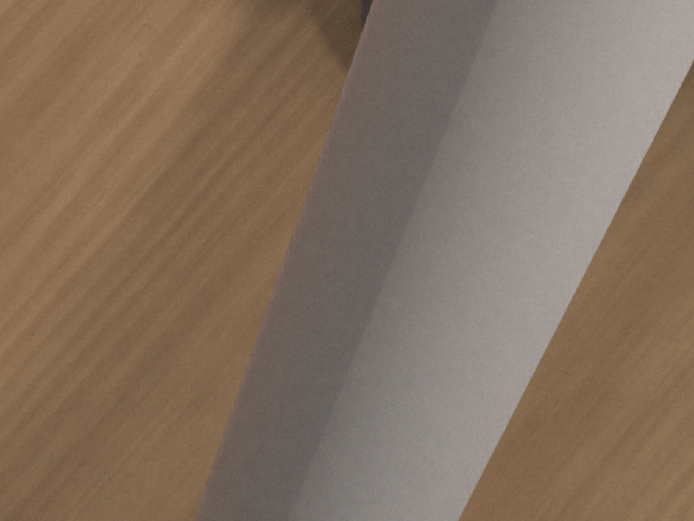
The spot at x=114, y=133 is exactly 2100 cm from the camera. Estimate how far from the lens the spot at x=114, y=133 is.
It looks closer to 61 cm, so I'd double-check that 2100 cm.
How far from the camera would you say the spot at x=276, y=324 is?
32.9 cm
